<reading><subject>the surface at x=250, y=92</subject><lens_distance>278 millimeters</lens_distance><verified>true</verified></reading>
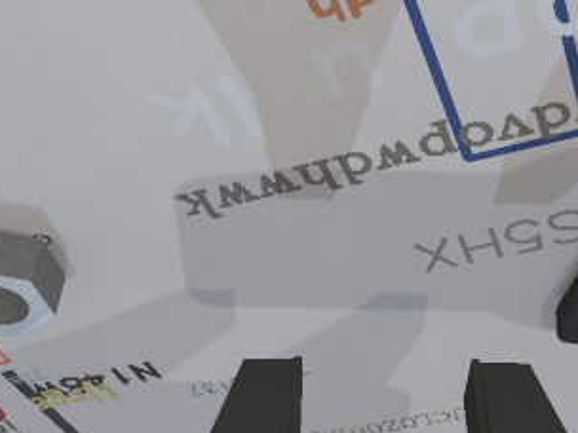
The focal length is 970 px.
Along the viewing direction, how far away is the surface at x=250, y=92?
278 millimeters
